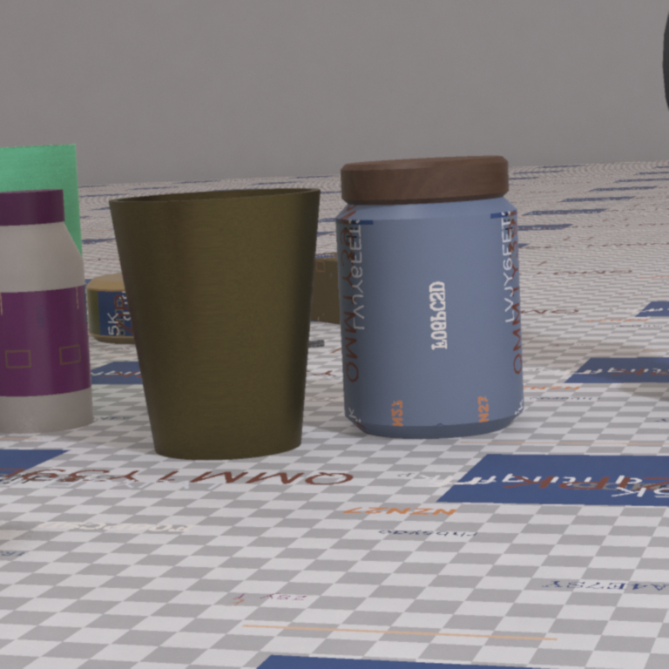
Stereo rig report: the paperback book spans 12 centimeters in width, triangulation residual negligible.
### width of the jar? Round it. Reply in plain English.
The physical width of the jar comes out to 7 centimeters.

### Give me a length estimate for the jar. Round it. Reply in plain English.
The span of the jar along its longest direction is 10 centimeters.

